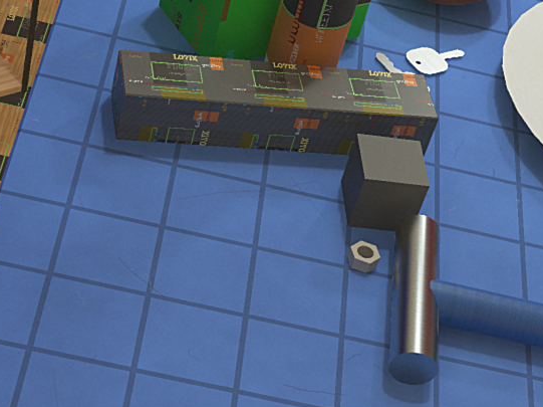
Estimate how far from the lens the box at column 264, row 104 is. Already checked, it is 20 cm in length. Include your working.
Actual size = 20.0 cm (your figure)
Endpoints: (110, 93), (438, 119)
Size in the image = √((438 − 110)² + (119 − 93)²) = 329 px
Focal length ≈ 1470 px
Distance = focal length × actual size ÷ size in the image = 1470 × 20.0 ÷ 329 = 89.4 cm
